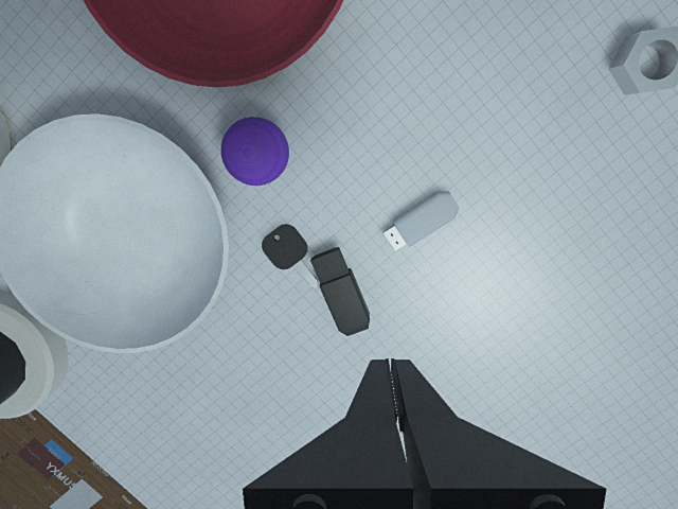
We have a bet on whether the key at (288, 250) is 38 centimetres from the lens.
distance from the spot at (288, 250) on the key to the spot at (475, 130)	13.9 centimetres
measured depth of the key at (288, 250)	31.3 centimetres
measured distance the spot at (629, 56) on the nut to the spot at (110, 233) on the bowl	32.9 centimetres
